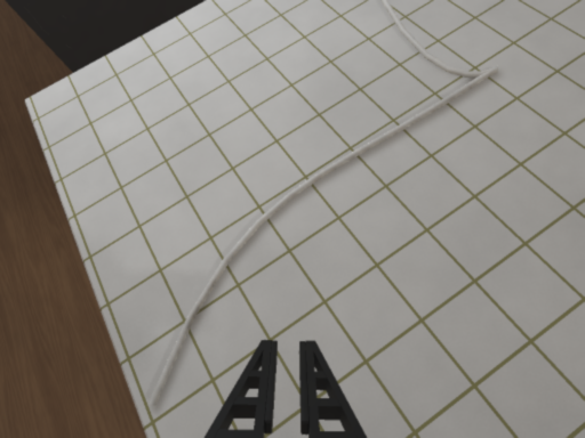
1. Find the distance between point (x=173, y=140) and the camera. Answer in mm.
The depth is 234 mm.
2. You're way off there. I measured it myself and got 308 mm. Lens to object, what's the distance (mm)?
You said it's 308 mm.
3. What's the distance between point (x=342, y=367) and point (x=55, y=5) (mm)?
I get 821 mm.
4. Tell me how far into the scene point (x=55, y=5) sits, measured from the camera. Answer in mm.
The camera is 623 mm from point (x=55, y=5).
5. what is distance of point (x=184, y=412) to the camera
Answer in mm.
It's 216 mm away.
